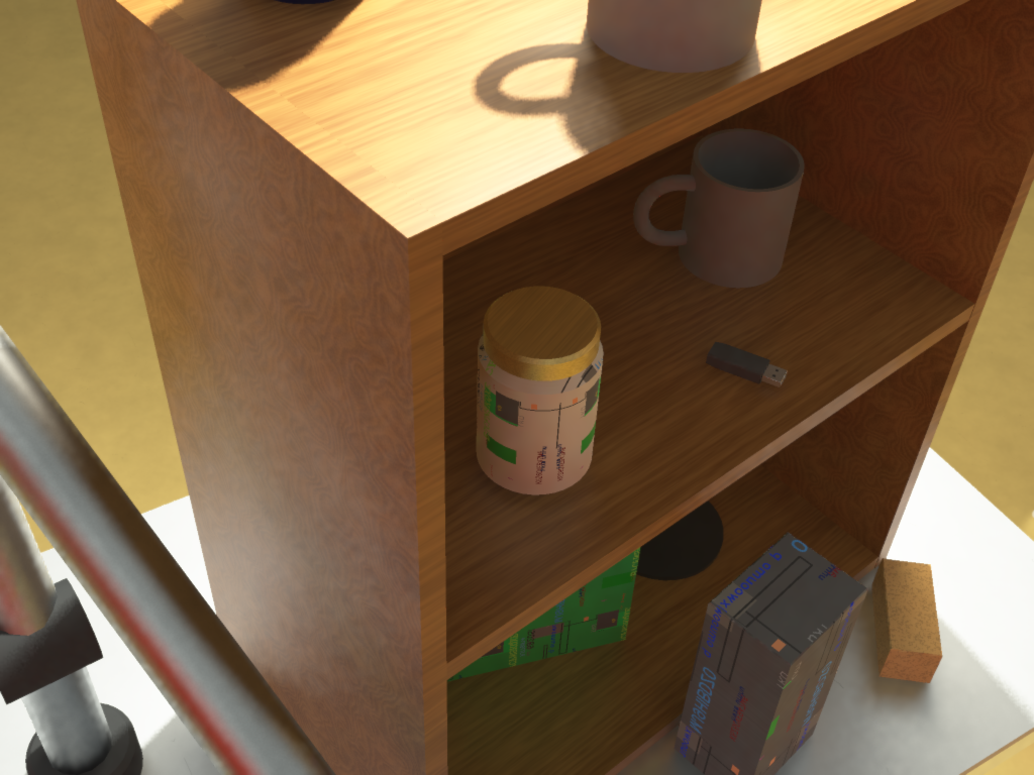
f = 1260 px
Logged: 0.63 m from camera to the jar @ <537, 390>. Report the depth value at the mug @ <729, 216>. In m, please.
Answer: 0.79
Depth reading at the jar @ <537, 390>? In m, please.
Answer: 0.63
